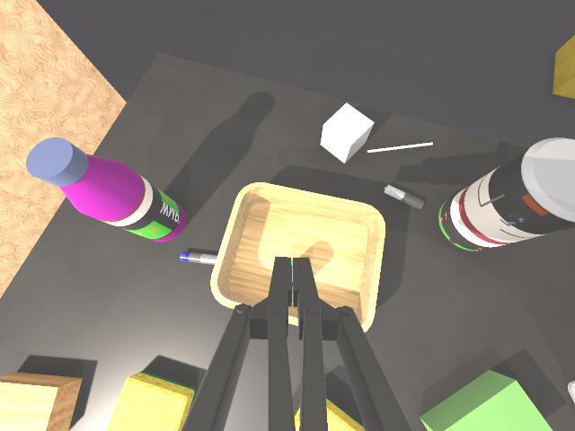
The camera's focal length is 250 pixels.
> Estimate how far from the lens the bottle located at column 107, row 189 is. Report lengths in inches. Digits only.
7.5
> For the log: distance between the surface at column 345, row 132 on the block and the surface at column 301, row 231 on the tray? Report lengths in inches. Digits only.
4.8
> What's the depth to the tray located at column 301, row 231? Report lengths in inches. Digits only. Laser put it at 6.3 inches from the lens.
6.3
